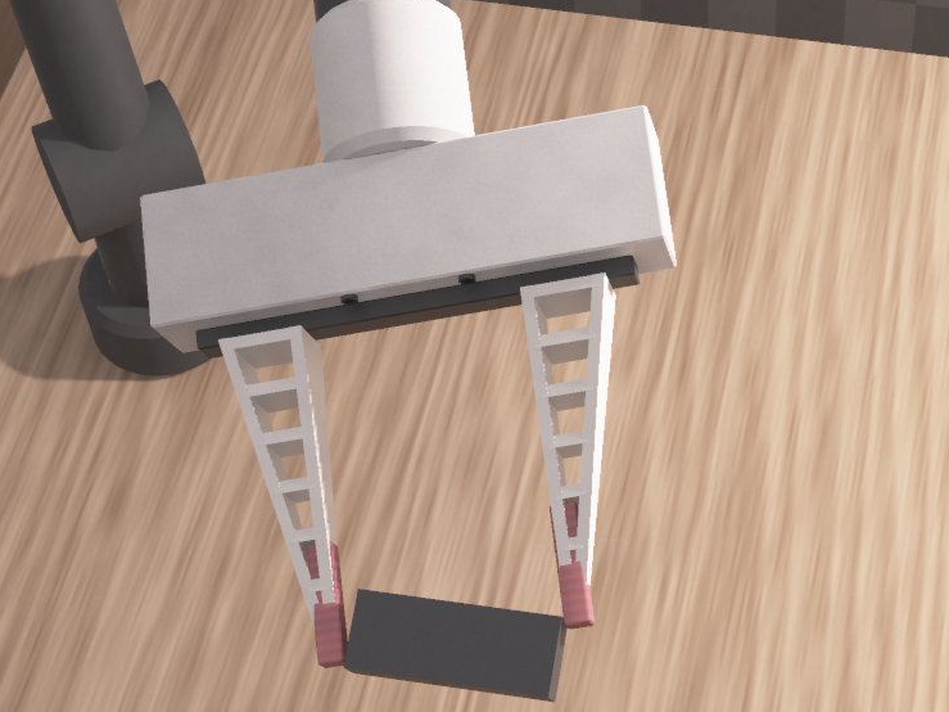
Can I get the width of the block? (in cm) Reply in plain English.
Approximately 2.3 centimeters.
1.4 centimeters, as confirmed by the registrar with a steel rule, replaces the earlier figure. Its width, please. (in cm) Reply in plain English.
Based on your figure, 1.4 centimeters.
